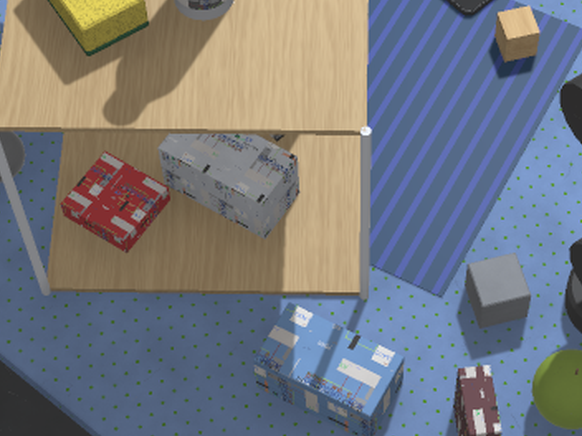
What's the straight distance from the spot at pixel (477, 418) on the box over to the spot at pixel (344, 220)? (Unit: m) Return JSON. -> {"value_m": 0.29}
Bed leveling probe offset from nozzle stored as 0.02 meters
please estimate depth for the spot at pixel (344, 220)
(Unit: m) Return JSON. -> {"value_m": 1.74}
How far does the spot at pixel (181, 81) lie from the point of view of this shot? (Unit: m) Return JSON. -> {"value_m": 1.47}
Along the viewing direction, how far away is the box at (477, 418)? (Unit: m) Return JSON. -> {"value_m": 1.54}
